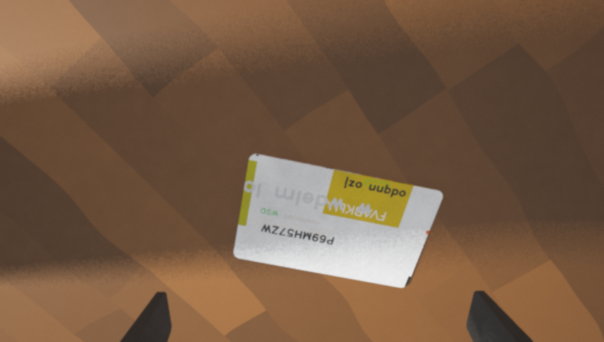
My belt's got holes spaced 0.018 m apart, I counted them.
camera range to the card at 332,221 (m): 0.168
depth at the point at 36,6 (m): 0.135
